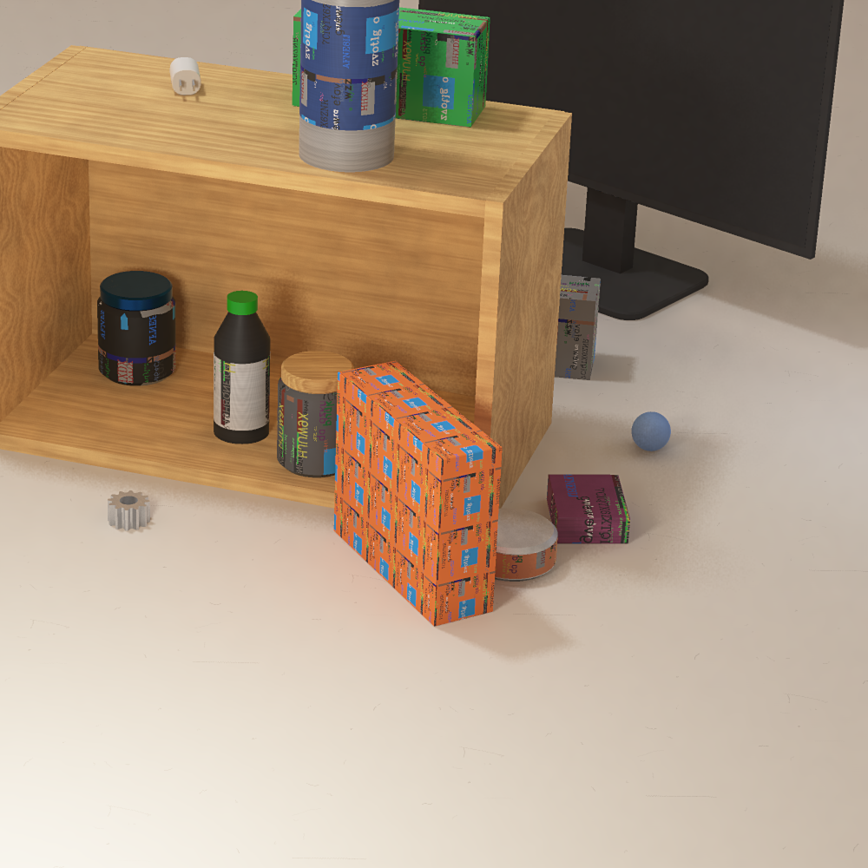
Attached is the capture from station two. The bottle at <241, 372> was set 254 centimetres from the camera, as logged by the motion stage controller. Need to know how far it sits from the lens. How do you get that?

Depth ≈ 254.0 cm (as stated)
There's nothing to calculate: the depth is 254.0 cm.
